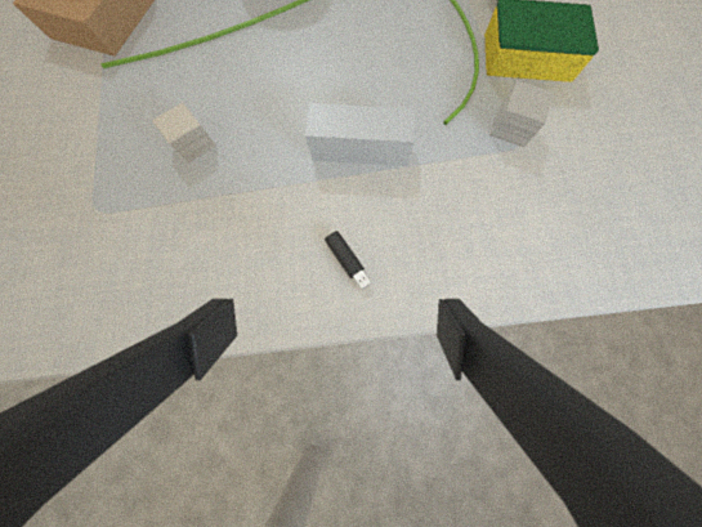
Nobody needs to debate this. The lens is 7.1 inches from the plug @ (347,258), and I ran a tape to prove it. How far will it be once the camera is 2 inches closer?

5.1 inches.

